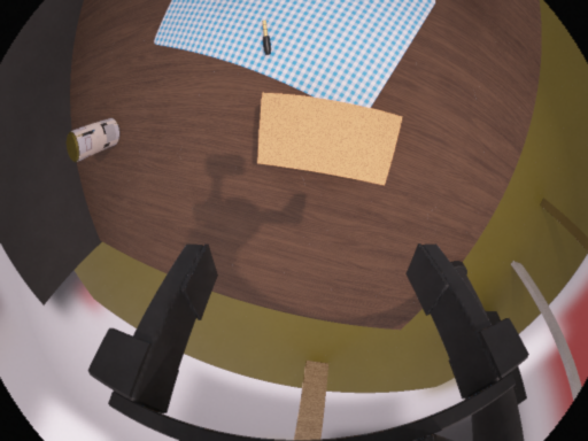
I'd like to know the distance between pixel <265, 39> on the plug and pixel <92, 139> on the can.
37.3 cm.
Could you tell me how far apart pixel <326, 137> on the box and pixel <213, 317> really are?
217.5 cm.
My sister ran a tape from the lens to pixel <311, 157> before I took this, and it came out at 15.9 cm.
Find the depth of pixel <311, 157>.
15.9 cm.
